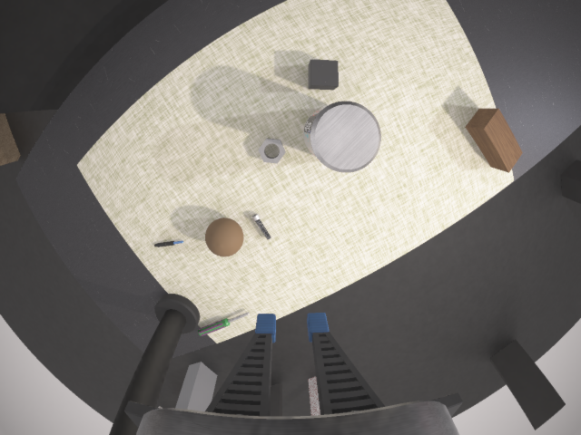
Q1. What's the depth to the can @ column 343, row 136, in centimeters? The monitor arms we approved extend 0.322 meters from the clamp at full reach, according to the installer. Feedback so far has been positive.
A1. Roughly 24.4 cm.

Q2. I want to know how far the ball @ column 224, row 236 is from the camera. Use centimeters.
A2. Roughly 34 cm.

